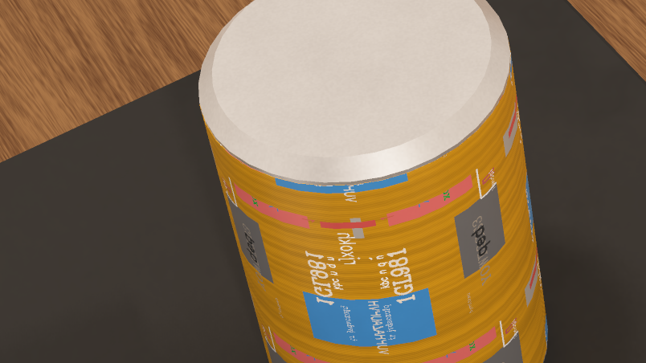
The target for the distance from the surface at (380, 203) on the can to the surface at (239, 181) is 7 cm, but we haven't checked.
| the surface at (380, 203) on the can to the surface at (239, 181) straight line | 3.5 cm |
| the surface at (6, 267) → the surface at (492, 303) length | 16.5 cm |
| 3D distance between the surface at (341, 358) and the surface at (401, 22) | 8.4 cm |
